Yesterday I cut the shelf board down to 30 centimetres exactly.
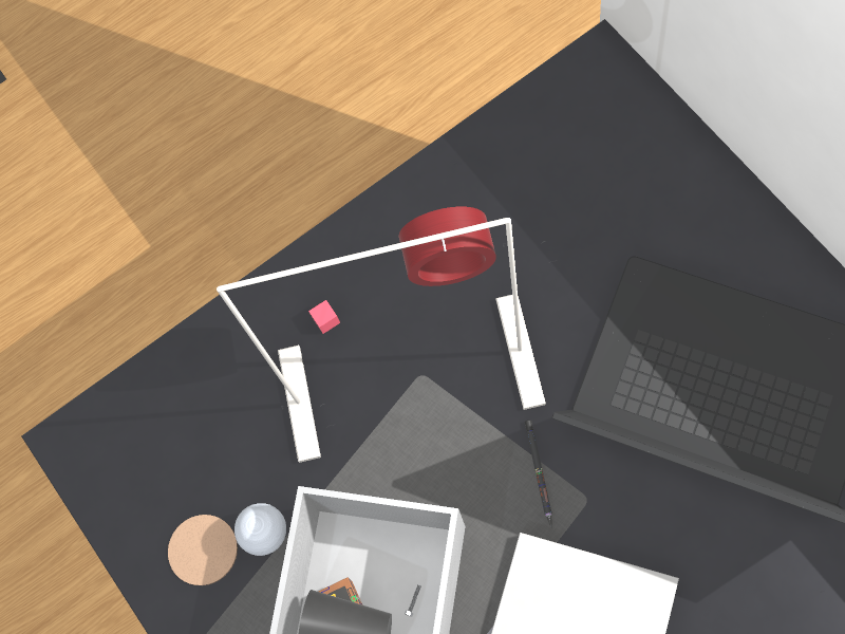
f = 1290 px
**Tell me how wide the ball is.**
6 centimetres

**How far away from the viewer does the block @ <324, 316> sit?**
176 centimetres

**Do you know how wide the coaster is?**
9 centimetres

